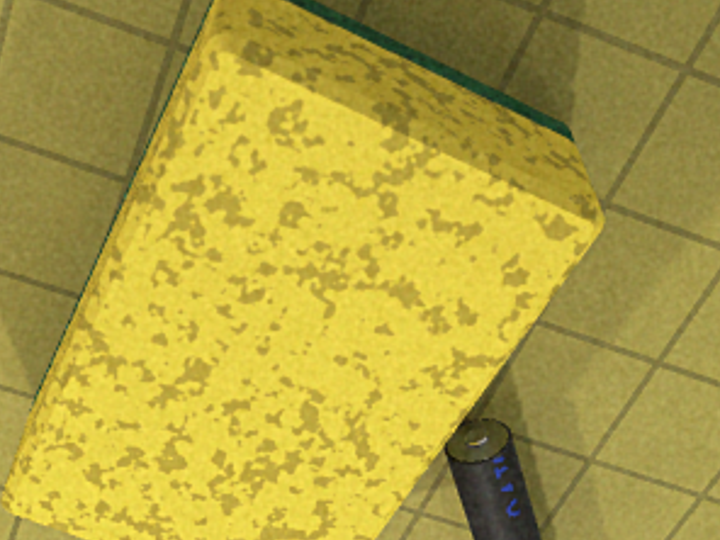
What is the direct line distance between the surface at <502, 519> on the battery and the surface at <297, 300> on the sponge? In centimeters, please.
The distance is about 8.1 cm.

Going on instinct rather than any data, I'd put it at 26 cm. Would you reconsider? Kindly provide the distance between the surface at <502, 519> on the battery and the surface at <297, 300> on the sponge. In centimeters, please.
Looks like 8.1 cm.

